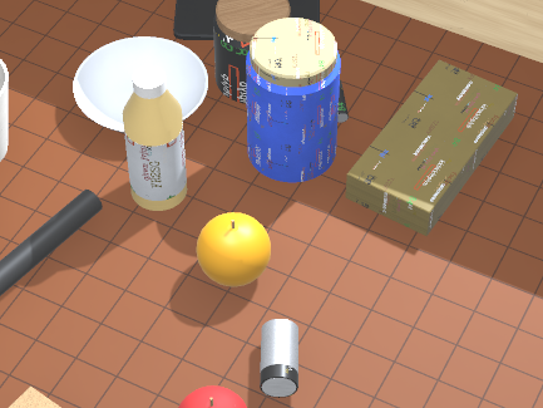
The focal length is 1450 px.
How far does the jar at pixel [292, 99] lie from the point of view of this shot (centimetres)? 132 centimeters.
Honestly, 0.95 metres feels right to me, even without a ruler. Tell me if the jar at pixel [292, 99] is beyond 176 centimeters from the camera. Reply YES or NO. NO.
